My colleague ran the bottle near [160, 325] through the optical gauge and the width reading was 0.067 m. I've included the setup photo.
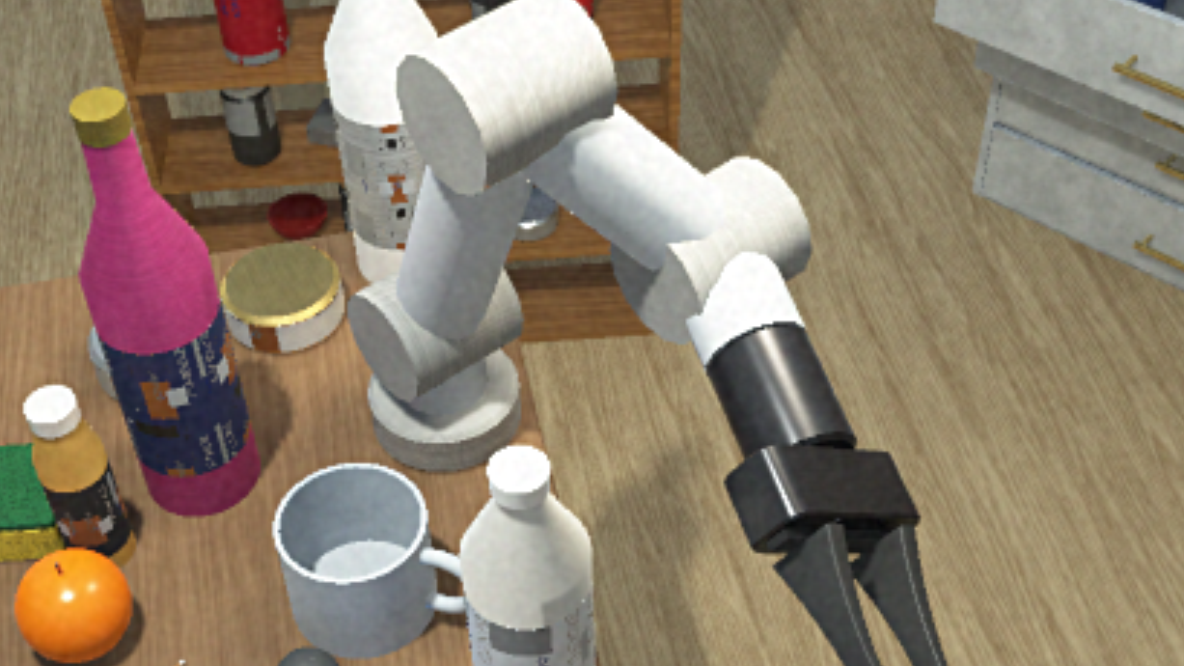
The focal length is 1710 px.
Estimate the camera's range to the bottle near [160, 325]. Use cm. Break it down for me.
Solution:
Actual span: about 6.7 cm, as given
Edge pixels: (95, 319), (216, 281)
Span in pixels = sqrt((216 - 95)^2 + (319 - 281)^2) = 127 px
Depth = focal length * actual span / span in pixels = 1710 * 6.7 / 127 = 90.2 cm
